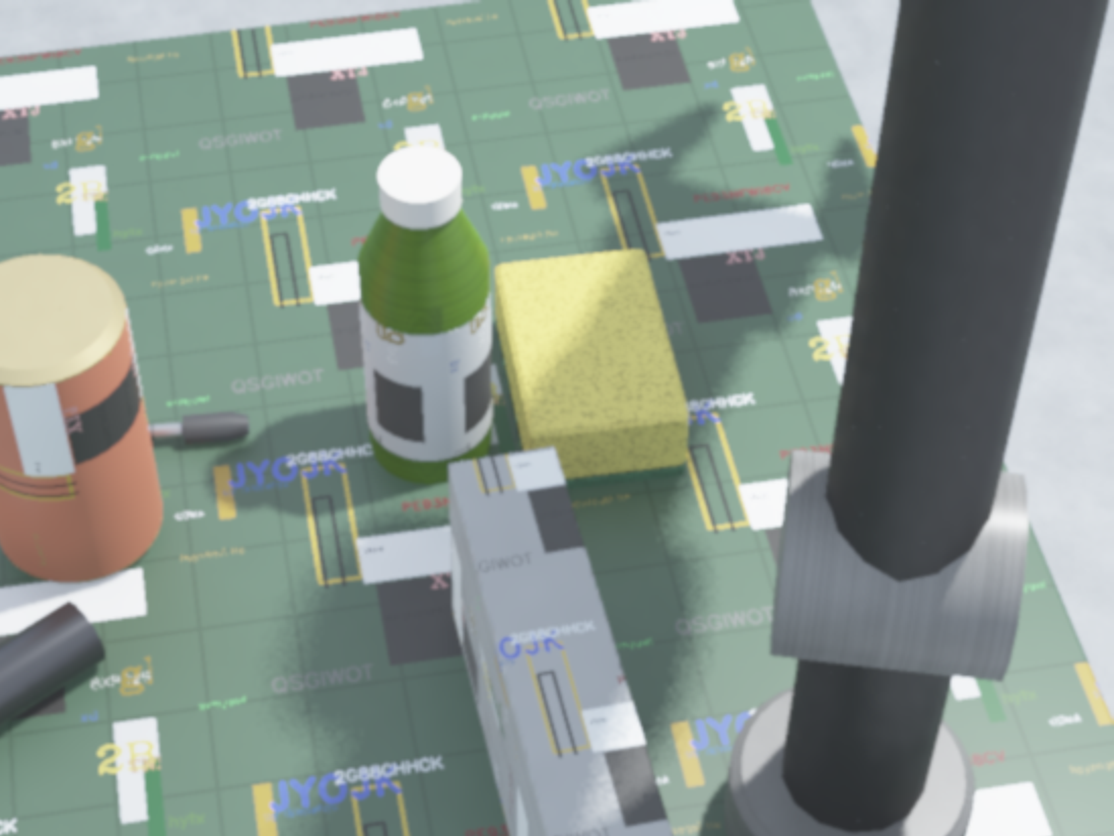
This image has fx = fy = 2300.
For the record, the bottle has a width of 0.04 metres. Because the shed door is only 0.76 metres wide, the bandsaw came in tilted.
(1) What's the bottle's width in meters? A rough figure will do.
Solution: The width across the bottle works out to 0.04 metres.
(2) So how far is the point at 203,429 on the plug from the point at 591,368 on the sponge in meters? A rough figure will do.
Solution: Straight-line distance, the point at 203,429 on the plug to the point at 591,368 on the sponge: 0.13 metres.
